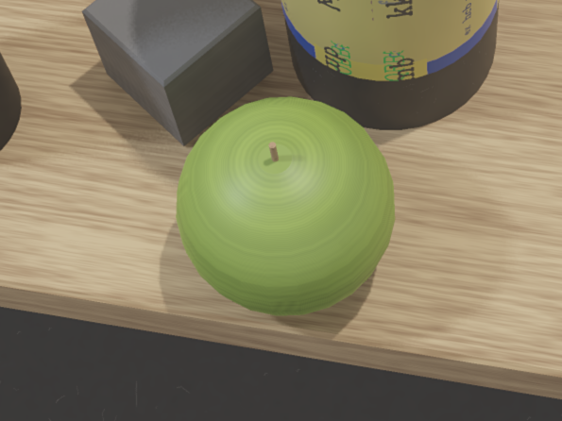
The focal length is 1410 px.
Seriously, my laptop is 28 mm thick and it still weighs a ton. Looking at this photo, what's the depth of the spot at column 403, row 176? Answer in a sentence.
The camera sees the spot at column 403, row 176 at a depth of 573 mm.
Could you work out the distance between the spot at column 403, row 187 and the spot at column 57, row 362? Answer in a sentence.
A string stretched from the spot at column 403, row 187 to the spot at column 57, row 362 would measure 814 mm.
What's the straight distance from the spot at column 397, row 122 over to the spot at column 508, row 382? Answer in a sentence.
Between the spot at column 397, row 122 and the spot at column 508, row 382, the distance is 115 mm.
